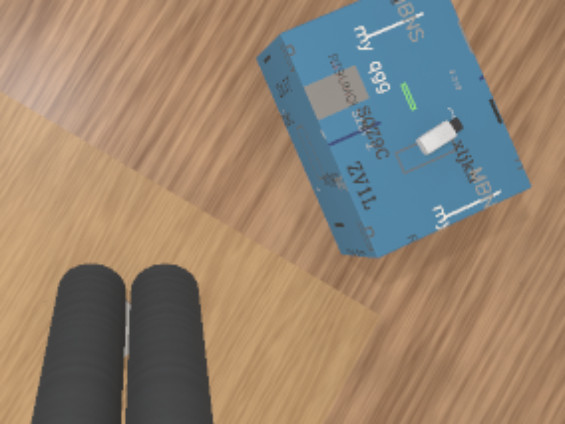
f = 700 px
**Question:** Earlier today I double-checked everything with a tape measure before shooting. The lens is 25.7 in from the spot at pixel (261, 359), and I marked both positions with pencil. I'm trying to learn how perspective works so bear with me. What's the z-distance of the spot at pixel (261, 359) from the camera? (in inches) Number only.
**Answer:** 25.7

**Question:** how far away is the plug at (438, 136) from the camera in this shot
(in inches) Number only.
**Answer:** 23.7

